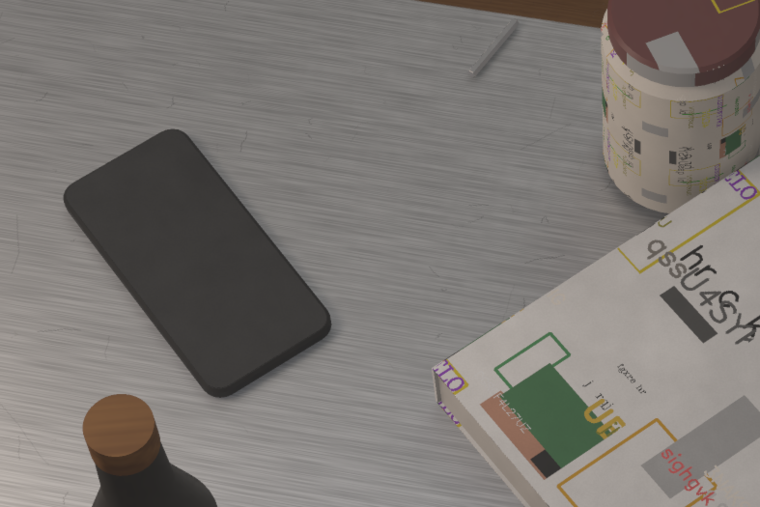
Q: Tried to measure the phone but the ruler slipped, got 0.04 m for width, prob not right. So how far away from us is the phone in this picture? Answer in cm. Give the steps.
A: Real size ≈ 7.8 cm
Edges: (139, 305), (253, 218)
Size in the image = sqrt((253 - 139)^2 + (305 - 218)^2) = 143 px
Focal length ≈ 2730 px
Depth = focal length * real size / size in the image = 2730 * 7.8 / 143 = 148.9 cm
